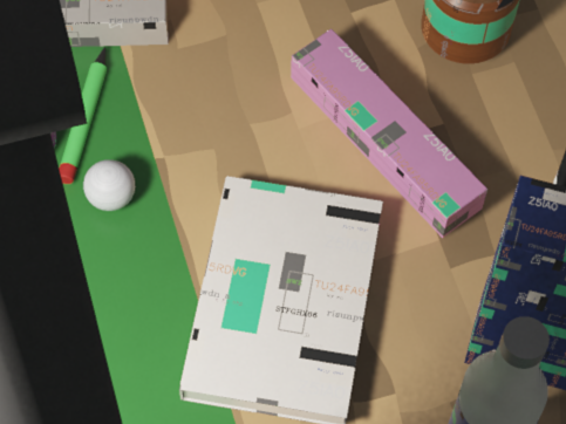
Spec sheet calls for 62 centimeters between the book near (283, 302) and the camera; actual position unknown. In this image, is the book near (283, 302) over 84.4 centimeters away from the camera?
Yes
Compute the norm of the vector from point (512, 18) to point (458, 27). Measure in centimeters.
Approximately 5.1 centimeters.
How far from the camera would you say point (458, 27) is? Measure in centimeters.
131 centimeters.
